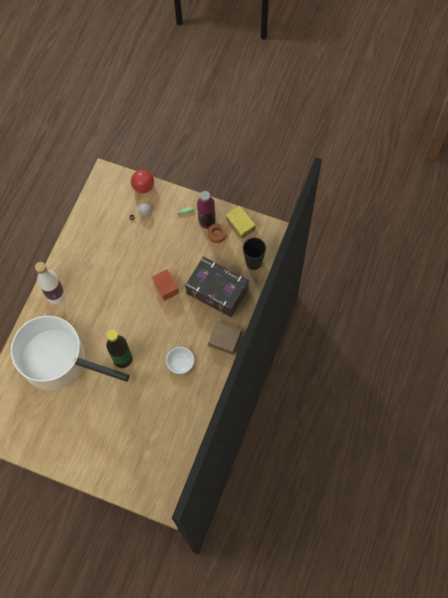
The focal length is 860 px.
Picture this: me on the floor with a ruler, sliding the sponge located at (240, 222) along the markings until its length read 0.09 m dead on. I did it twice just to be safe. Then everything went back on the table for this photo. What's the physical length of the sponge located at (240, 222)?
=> 0.09 m
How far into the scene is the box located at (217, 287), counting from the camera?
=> 2.54 m
